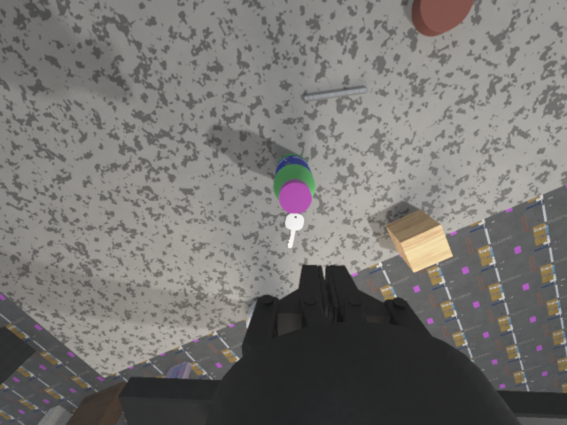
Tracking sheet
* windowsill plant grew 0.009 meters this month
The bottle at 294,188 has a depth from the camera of 0.221 meters.
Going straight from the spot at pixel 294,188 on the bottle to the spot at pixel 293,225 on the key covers 0.145 meters.
